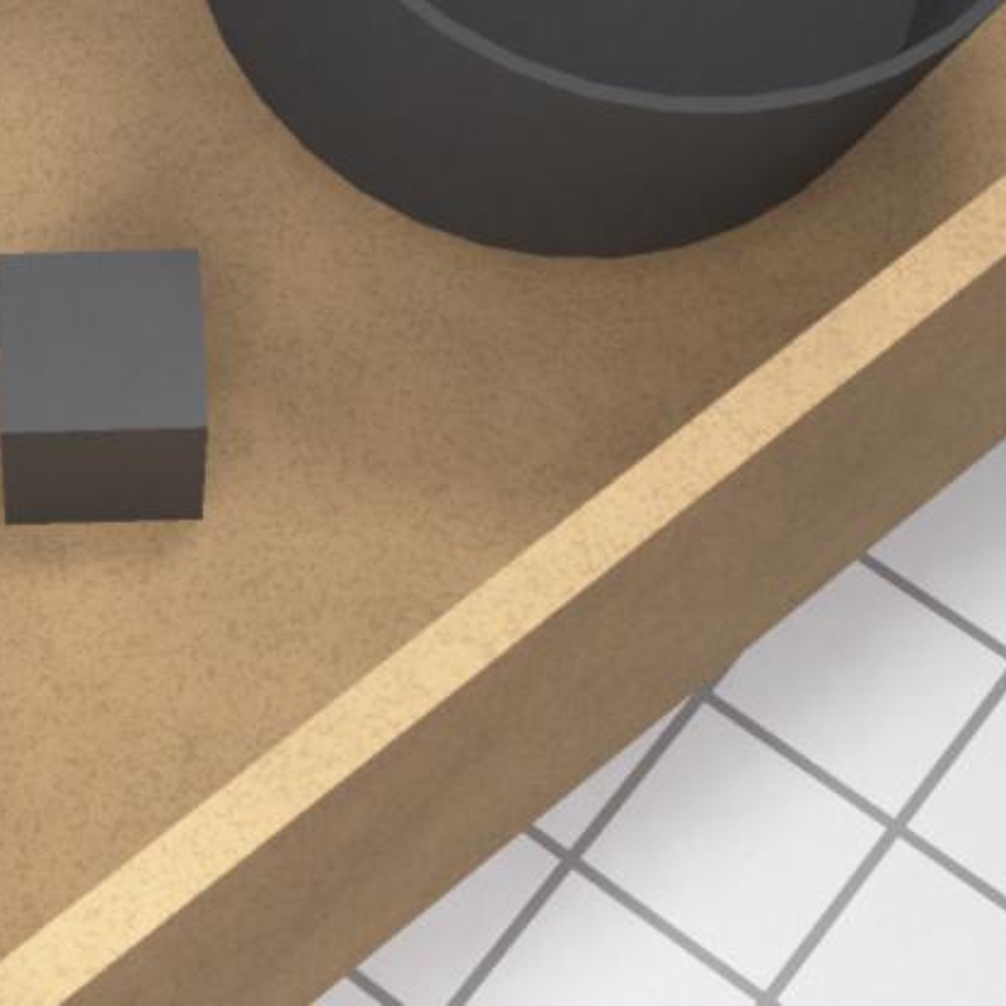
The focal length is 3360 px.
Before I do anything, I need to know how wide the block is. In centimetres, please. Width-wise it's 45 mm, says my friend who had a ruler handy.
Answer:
4.5cm
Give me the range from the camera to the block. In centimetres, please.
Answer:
roughly 74.5cm
